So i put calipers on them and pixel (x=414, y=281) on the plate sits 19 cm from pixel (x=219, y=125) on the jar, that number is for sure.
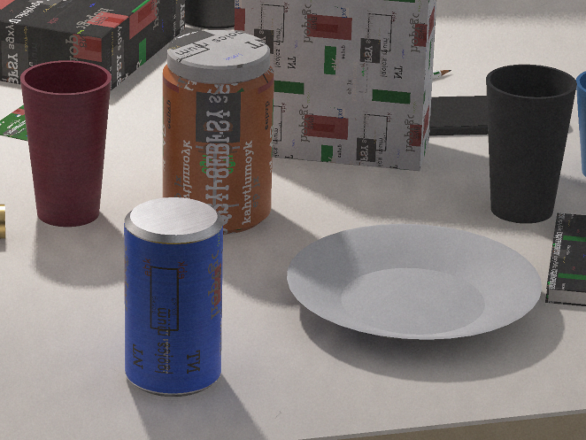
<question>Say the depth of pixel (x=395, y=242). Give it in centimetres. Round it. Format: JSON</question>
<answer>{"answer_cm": 183}</answer>
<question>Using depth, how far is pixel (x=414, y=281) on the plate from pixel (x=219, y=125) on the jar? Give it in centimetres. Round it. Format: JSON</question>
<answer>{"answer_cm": 19}</answer>
